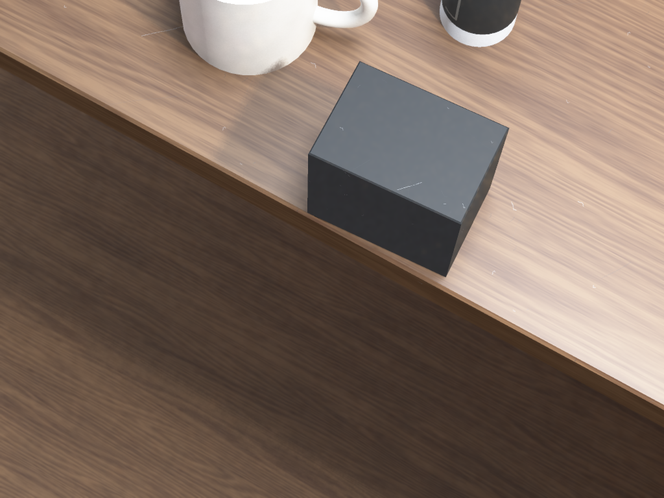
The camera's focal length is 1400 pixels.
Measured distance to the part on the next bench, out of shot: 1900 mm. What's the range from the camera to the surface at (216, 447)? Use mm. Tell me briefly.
1459 mm.
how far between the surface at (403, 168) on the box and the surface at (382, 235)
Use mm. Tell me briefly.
Somewhere around 65 mm.
